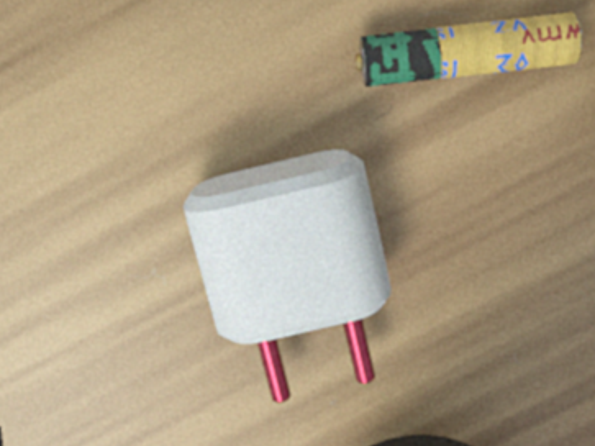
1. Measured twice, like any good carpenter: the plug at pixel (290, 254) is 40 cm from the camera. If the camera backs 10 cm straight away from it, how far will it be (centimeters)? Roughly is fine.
It works out to 50 cm.
